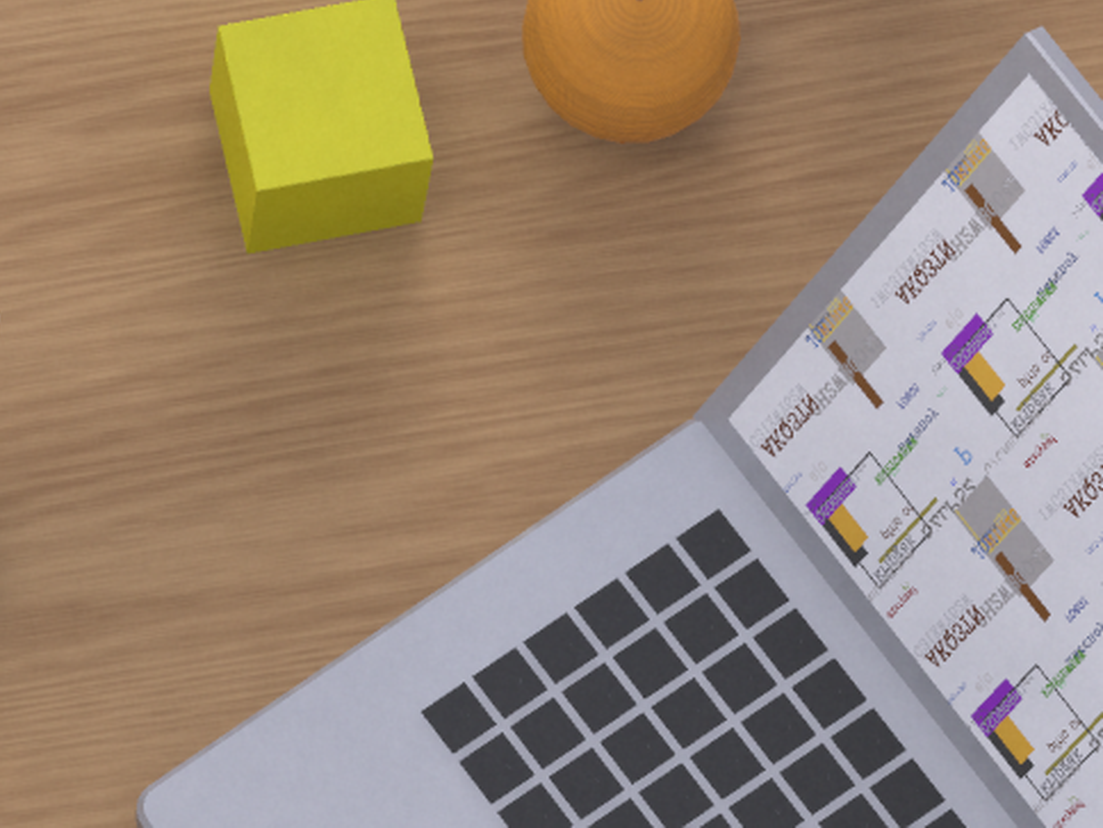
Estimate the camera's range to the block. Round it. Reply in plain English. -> Somewhere near 10 feet.
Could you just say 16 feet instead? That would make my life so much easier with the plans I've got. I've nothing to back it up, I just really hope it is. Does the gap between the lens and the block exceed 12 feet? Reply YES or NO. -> NO
